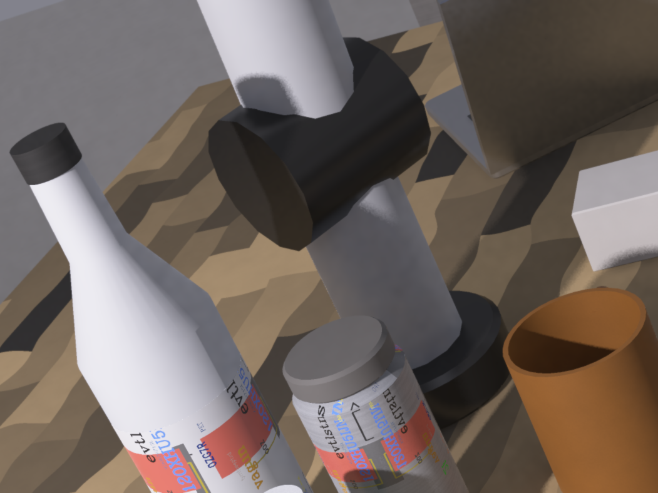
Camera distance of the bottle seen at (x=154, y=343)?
approx. 0.695 m

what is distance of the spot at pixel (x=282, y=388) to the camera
approx. 1.01 m

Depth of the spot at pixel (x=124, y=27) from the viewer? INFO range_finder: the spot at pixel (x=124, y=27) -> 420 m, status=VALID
I think there's been a mix-up: it looks like 5.472 m, not 420 m.

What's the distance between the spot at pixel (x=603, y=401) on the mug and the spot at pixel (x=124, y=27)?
approx. 4.925 m

